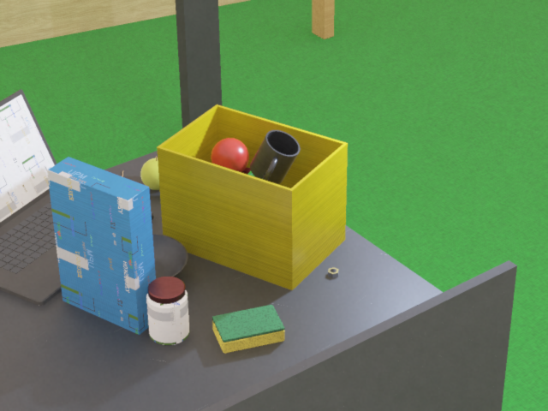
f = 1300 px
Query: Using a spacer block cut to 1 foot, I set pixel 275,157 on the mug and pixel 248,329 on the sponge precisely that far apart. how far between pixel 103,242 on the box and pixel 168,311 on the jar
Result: 0.5 feet
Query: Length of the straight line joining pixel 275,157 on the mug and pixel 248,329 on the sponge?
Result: 1 foot
